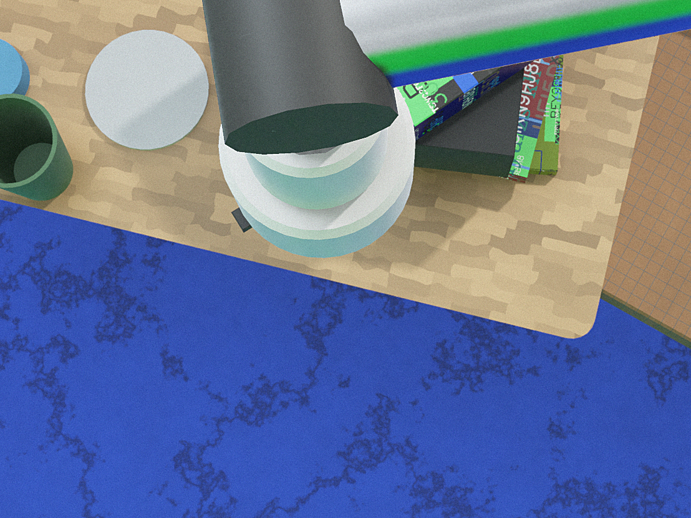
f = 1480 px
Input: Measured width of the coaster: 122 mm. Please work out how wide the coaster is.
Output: Using the given value, 122 mm.
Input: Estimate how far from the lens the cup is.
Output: Depth: 1455 mm.
